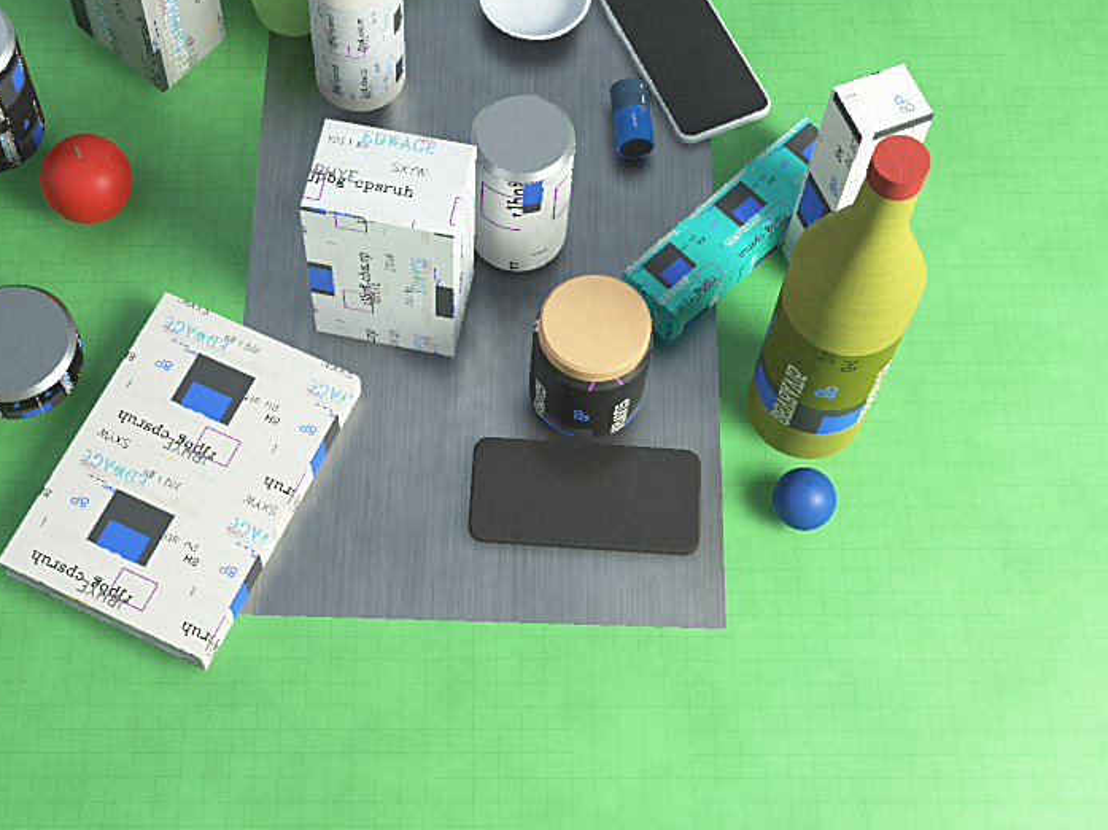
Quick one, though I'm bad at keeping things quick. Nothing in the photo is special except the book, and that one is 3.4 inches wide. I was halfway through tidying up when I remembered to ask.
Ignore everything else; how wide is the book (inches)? 3.4 inches wide.
